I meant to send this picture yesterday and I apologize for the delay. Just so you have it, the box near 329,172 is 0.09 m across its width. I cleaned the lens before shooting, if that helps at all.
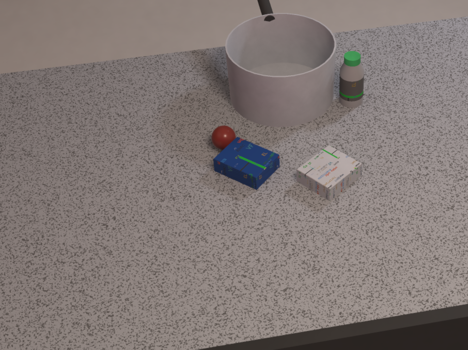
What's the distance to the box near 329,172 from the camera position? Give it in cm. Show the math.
Actual size = 9.0 cm (as stated)
Endpoints: (309, 188), (349, 156)
Size in pixels = √((349 - 309)² + (188 - 156)²) = 51 px
Focal length ≈ 1020 px
Distance from the camera = focal length × actual size / size in pixels = 1020 × 9.0 / 51 = 180.0 cm
